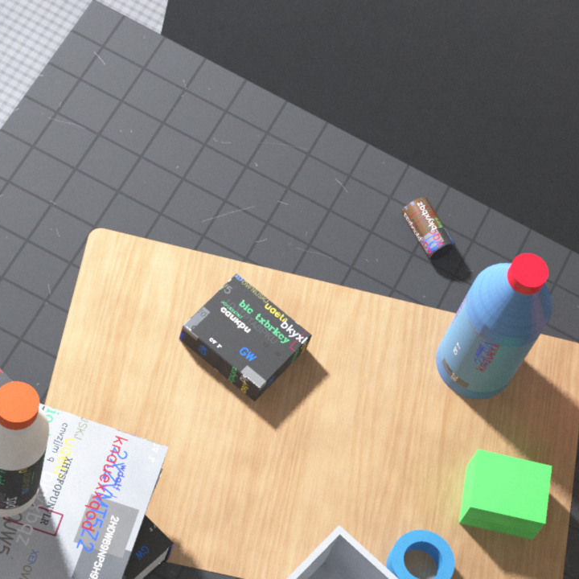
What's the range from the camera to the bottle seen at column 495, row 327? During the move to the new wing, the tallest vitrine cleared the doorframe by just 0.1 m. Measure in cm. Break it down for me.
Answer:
True span ≈ 6.6 cm
Endpoints: (462, 303), (533, 346)
Span in pixels = √((533 - 462)² + (346 - 303)²) = 83 px
Focal length ≈ 2010 px
Depth = focal length · true span / span in pixels = 2010 · 6.6 / 83 = 159.8 cm
